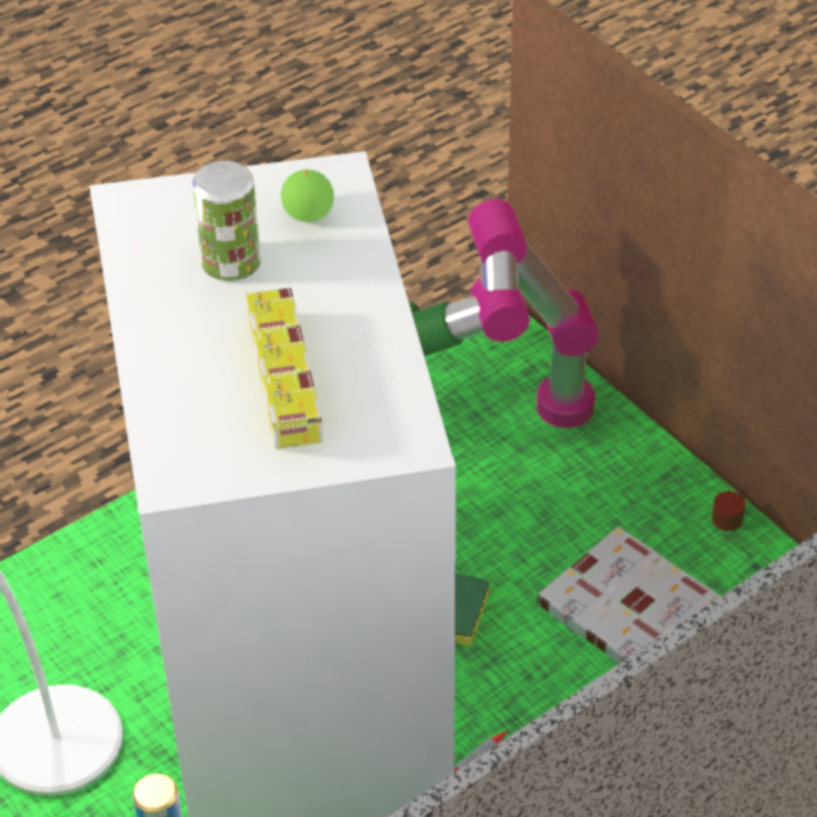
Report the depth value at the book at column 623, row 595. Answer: 288 centimetres
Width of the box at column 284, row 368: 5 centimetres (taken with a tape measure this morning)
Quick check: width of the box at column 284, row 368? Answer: 5 centimetres
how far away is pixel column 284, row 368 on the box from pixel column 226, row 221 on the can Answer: 19 centimetres
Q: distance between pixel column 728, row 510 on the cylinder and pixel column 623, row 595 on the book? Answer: 20 centimetres
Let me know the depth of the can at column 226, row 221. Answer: 223 centimetres
